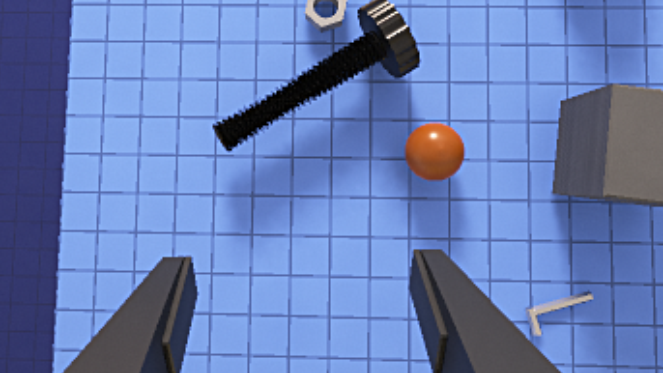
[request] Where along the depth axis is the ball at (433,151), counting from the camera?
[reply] The depth at the ball at (433,151) is 229 mm.
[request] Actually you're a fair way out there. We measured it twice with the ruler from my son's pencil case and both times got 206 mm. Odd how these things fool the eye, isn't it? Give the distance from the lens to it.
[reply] The z-distance from the camera to the ball at (433,151) is 206 mm.
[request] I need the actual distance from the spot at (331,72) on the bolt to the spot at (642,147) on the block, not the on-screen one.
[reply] Going straight from the spot at (331,72) on the bolt to the spot at (642,147) on the block covers 120 mm.
